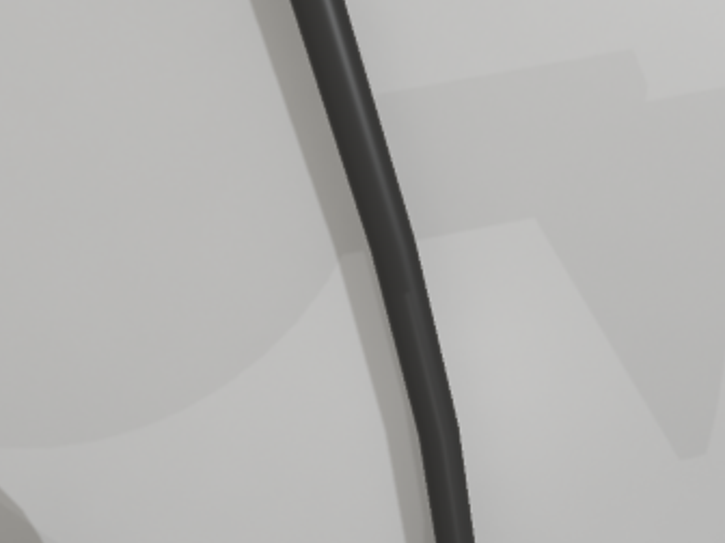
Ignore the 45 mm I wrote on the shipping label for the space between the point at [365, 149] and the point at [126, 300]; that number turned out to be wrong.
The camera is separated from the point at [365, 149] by 108 mm.
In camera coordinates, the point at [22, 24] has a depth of 106 mm.
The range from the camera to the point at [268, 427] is 127 mm.
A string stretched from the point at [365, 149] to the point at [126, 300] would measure 36 mm.
